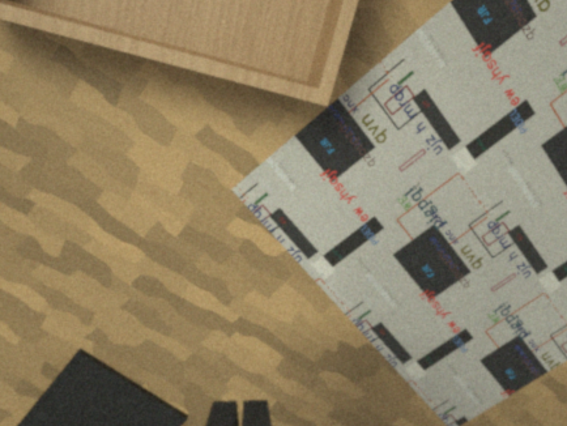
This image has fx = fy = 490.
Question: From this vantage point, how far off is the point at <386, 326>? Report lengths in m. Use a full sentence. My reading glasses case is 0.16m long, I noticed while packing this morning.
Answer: In camera coordinates, the point at <386, 326> has a depth of 0.28m.

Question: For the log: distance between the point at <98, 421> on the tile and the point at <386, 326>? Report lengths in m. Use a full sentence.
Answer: In the real scene, the point at <98, 421> on the tile and the point at <386, 326> are separated by 0.184m, point to point.

